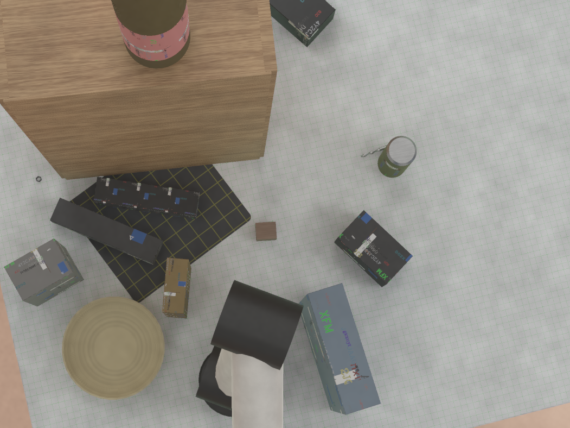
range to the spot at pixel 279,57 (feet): 7.4
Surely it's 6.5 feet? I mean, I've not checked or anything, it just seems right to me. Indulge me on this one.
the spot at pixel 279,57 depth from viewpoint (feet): 7.4
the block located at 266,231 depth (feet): 7.2
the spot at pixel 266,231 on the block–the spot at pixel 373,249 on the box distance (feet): 0.6
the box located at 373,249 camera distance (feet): 7.1
